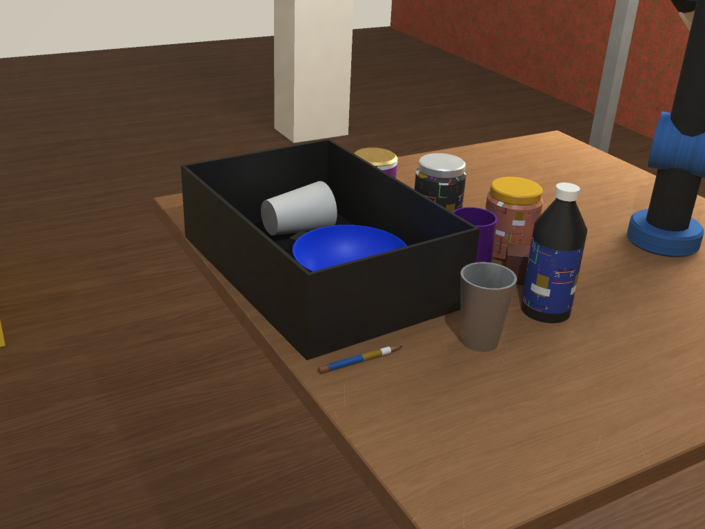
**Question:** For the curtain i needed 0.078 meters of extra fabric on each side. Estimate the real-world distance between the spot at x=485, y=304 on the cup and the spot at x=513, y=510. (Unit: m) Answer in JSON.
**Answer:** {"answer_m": 0.273}

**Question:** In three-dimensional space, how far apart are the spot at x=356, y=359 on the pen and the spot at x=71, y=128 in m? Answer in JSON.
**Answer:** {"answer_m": 3.337}

